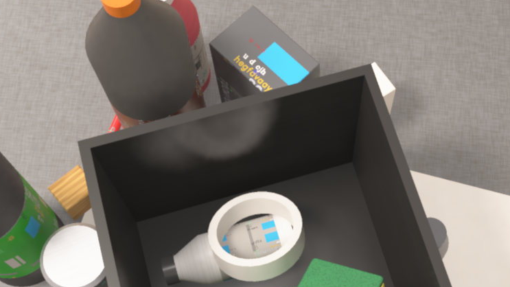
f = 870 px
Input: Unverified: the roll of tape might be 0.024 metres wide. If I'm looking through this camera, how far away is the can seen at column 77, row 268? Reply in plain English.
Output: It's about 0.788 metres away.
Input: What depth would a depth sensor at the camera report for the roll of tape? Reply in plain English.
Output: About 0.813 metres.
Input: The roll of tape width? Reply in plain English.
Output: Approximately 0.091 metres.
